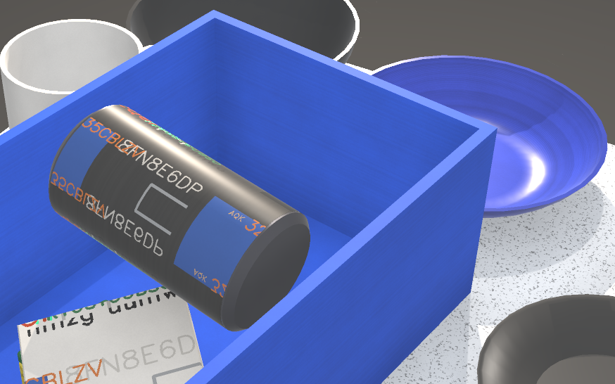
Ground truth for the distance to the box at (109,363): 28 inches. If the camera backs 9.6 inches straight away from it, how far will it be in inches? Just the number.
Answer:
37.6
